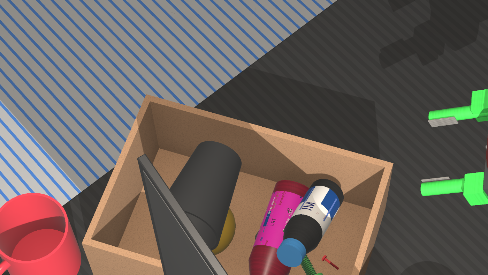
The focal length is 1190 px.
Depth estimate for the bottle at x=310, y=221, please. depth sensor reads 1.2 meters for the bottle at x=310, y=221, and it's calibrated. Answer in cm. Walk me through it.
Distance from the camera: about 120.0 cm, as given
Answer: 120.0 cm
